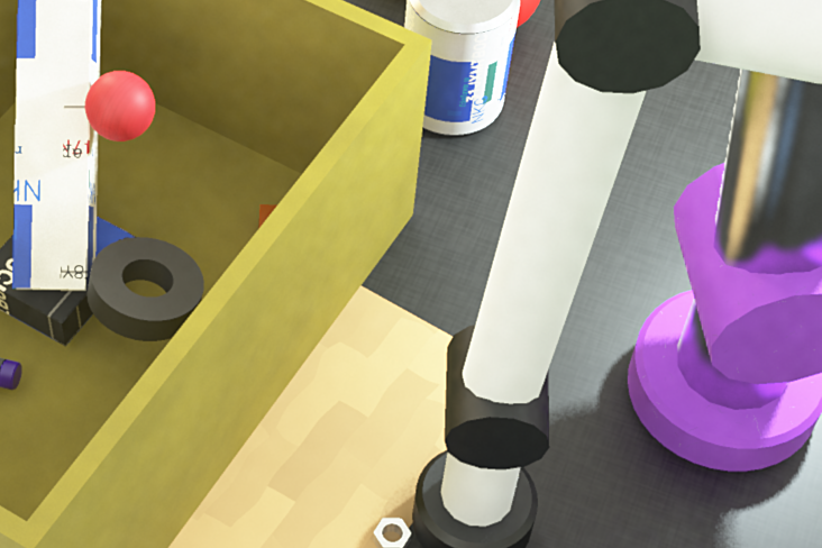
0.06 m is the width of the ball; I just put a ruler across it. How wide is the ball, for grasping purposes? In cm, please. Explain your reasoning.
Actual span = 6.0 cm (from the question)
Answer: 6.0 cm
